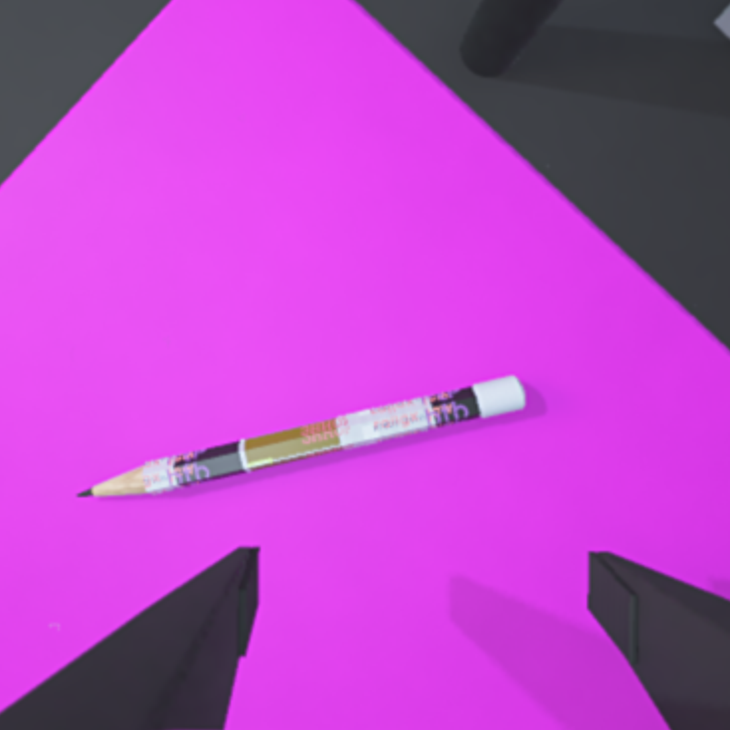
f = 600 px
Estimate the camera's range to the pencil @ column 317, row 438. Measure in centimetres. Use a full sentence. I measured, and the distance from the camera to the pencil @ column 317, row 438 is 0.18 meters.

In camera coordinates, the pencil @ column 317, row 438 has a depth of 18 cm.

